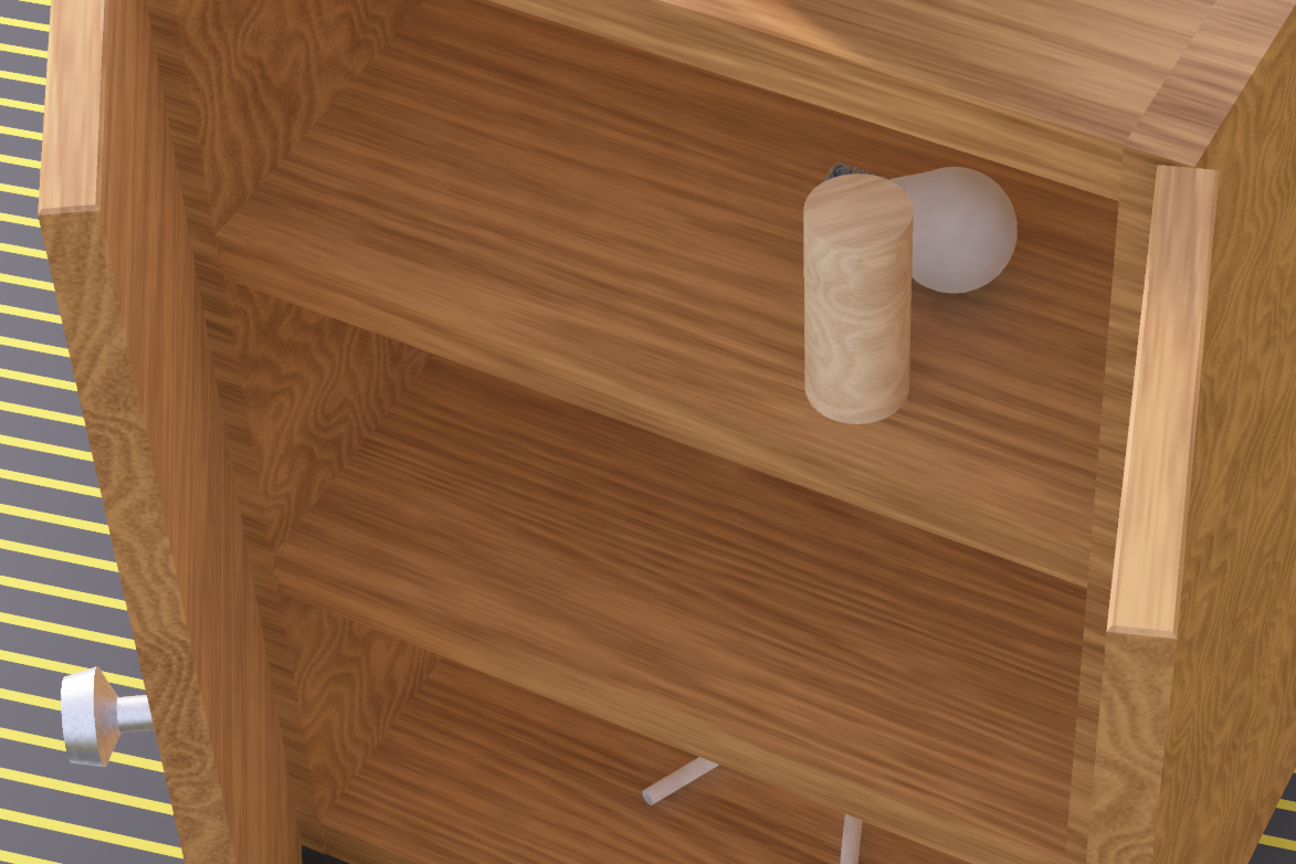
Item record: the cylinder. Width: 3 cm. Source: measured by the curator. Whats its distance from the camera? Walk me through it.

Physical span: about 3.0 cm (from the question)
Opposite edges: (804, 298), (910, 298)
Span in pixels = 910 - 804 = 106 px
Focal length: about 3430 px
Depth = focal length * physical span / span in pixels = 3430 * 3.0 / 106 = 97.1 cm
